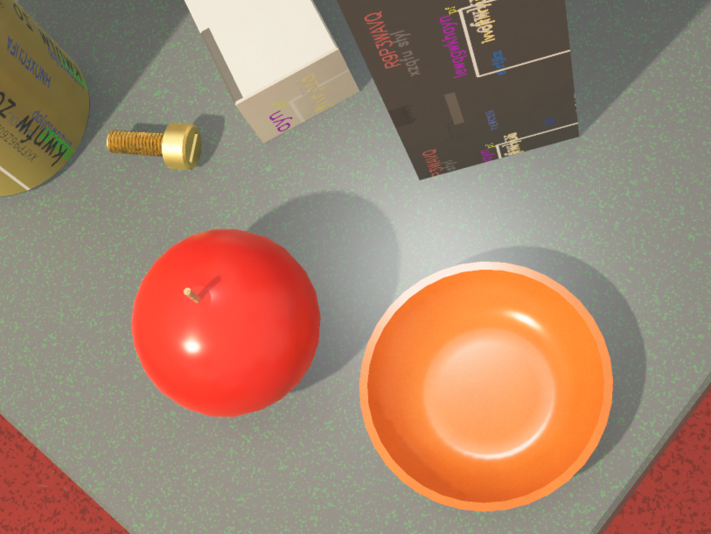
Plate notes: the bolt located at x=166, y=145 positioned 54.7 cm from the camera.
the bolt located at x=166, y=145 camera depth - 54.7 cm.
